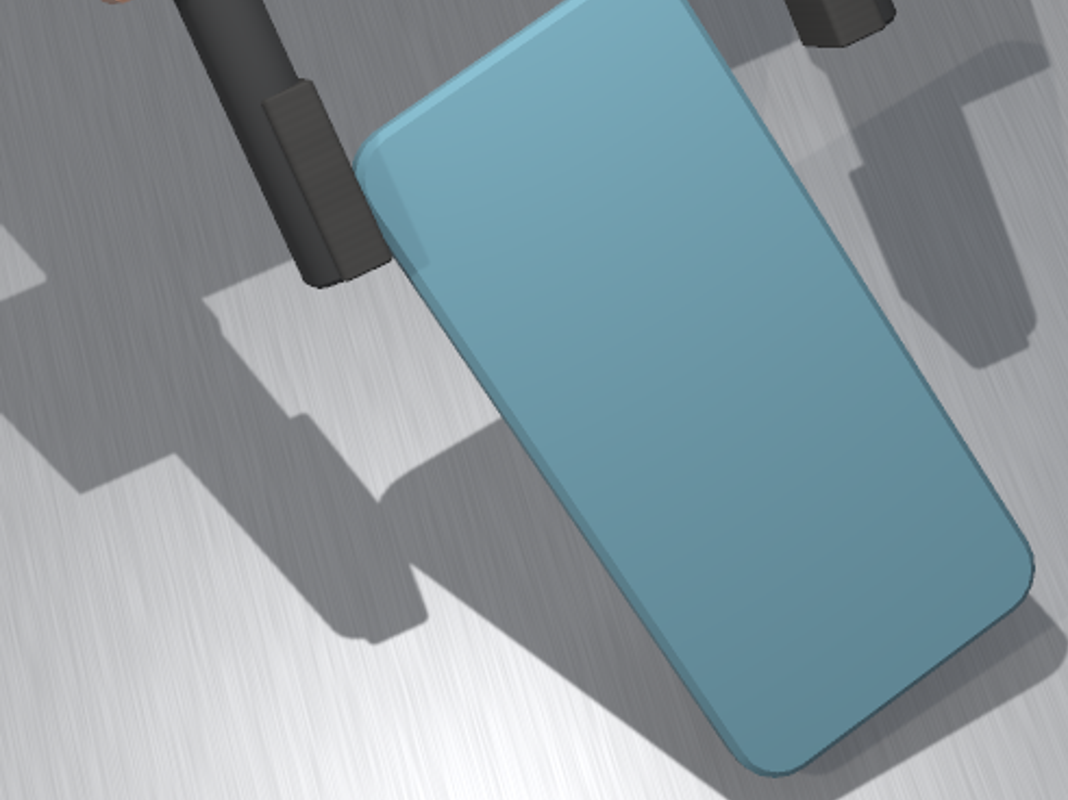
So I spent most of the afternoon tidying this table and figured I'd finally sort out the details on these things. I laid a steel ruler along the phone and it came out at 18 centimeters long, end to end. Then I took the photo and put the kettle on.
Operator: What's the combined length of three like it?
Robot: That would be 54 centimeters.
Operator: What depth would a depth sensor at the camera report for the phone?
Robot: Depth: 70.3 centimeters.
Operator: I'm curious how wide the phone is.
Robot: 8.7 centimeters
